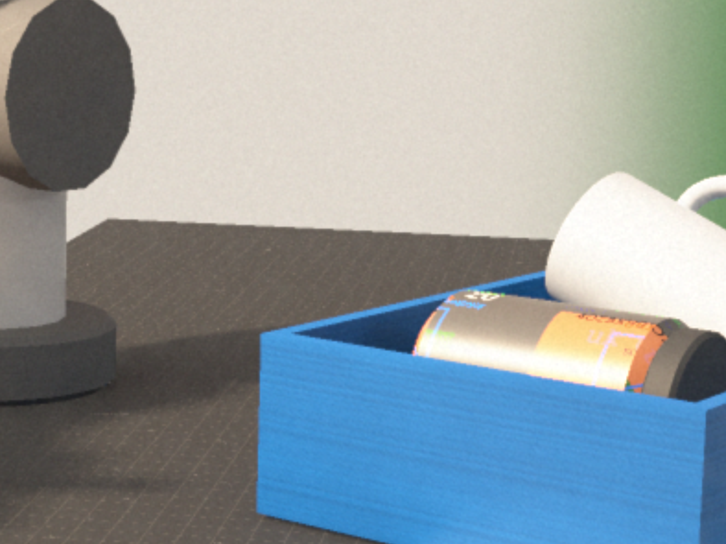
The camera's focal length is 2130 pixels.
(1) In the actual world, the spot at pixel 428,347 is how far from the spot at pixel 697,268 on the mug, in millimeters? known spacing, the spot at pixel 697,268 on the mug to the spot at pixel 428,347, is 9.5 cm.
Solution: 95 mm
